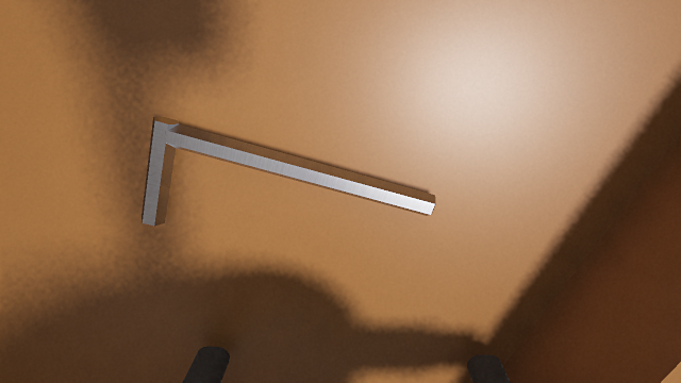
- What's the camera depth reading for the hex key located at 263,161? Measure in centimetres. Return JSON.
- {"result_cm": 10.8}
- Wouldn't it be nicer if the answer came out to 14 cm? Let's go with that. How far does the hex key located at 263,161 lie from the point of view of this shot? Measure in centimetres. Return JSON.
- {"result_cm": 10.8}
